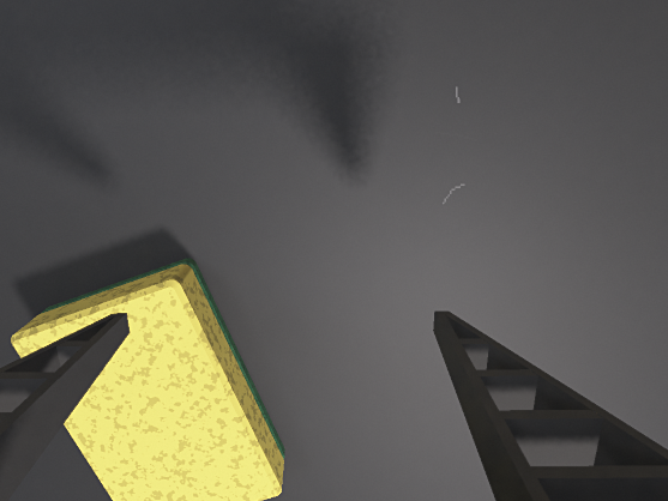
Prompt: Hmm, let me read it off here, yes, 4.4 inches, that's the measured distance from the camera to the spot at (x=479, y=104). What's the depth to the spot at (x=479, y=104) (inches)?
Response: 4.4 inches, as you mentioned.

